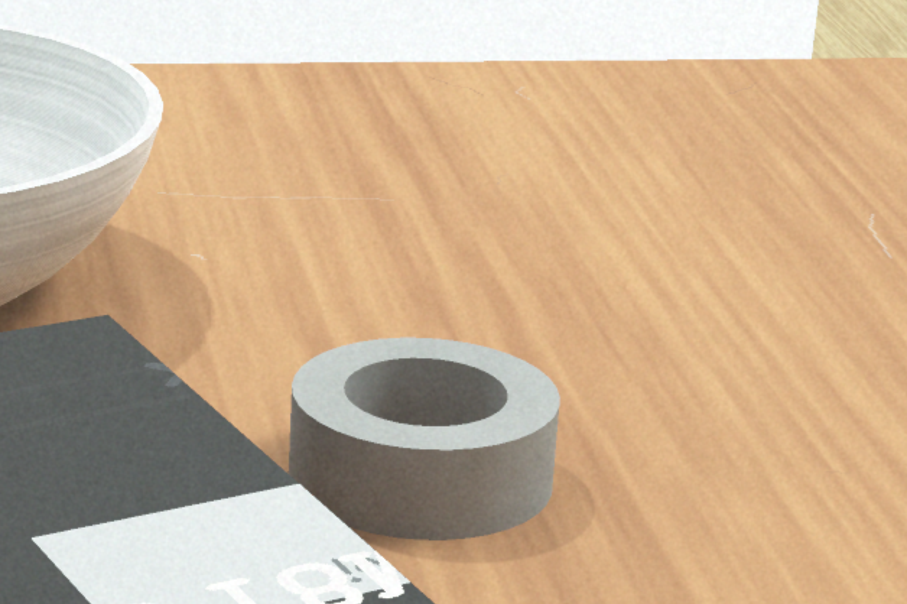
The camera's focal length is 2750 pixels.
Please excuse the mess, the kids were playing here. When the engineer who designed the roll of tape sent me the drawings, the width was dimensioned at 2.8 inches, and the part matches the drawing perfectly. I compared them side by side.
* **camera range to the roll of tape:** 28.2 inches
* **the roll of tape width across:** 2.8 inches
